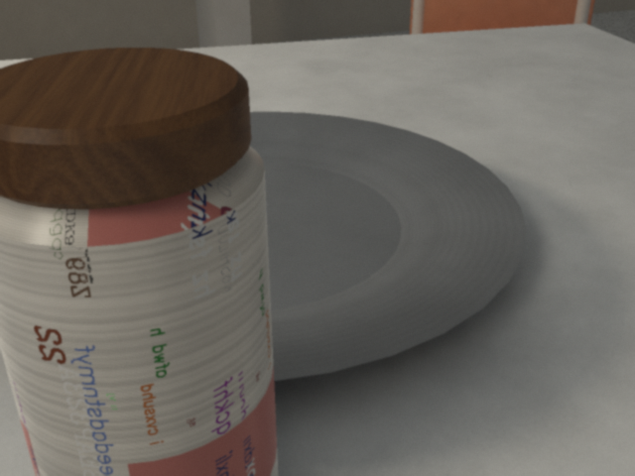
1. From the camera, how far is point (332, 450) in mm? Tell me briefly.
Depth: 218mm.
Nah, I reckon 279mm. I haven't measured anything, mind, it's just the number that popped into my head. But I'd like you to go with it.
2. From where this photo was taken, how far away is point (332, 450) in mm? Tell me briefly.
Maybe 218mm.
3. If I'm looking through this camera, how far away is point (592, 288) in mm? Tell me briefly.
It's 295mm away.
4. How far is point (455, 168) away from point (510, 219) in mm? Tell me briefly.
Estimated: 60mm.
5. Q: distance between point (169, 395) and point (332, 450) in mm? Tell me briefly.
roughly 86mm
